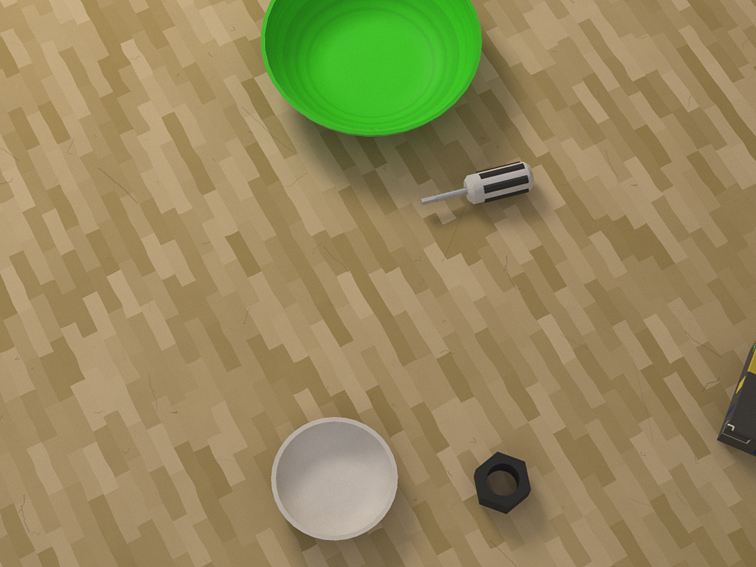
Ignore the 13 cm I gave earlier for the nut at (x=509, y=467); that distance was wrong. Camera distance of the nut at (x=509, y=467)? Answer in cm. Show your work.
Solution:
True size ~ 3.7 cm
Endpoints: (474, 472), (529, 492)
Size in pixels = sqrt((529 - 474)**2 + (492 - 472)**2) = 59 px
Focal length ~ 1400 px
Distance = focal length * true size / size in pixels = 1400 * 3.7 / 59 = 87.8 cm
